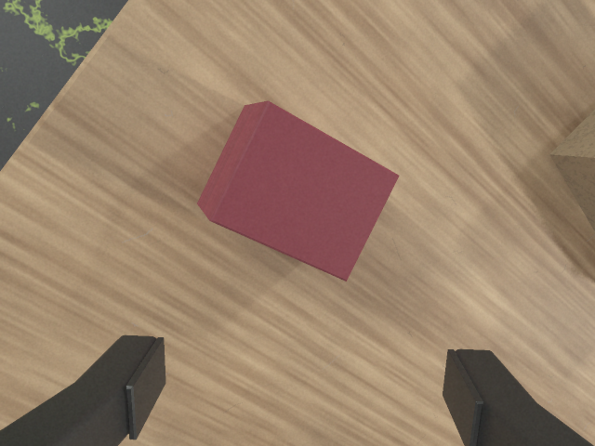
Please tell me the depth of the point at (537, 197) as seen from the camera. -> 239 millimeters.
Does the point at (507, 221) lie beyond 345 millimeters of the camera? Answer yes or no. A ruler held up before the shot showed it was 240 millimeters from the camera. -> No.
